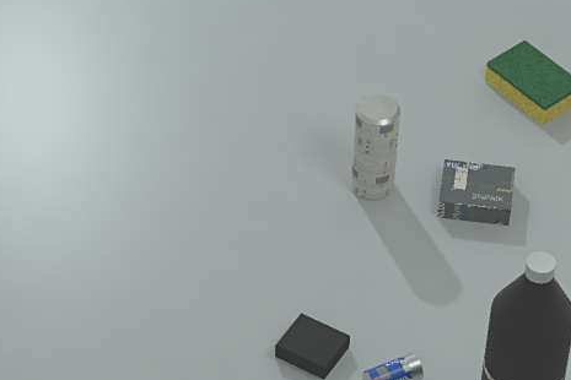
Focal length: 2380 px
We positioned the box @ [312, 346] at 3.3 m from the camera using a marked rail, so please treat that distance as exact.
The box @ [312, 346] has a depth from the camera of 3.3 m.
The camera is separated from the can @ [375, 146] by 3.5 m.
